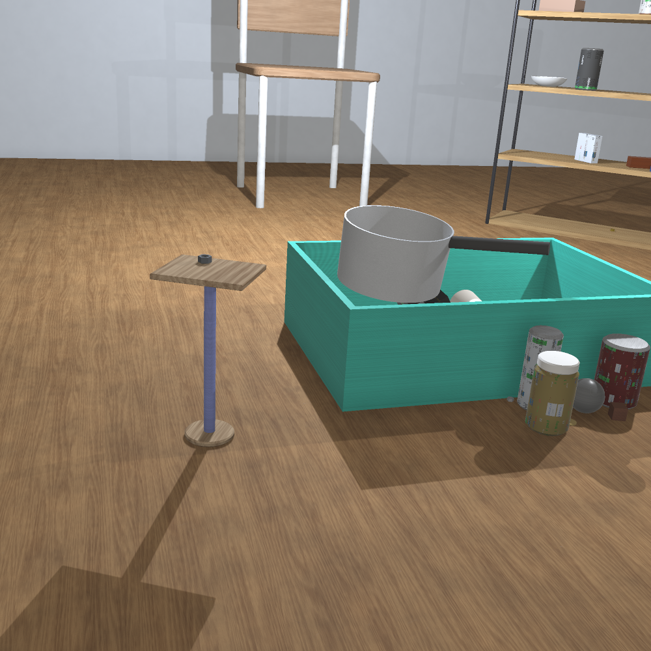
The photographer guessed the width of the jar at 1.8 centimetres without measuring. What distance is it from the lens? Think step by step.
Real span ~ 6.3 cm
Opposite edges: (531, 389), (574, 397)
Apparent span = sqrt((574 - 531)**2 + (397 - 389)**2) = 44 px
Focal length ~ 730 px
Depth = focal length * real span / apparent span = 730 * 6.3 / 44 = 104.5 cm
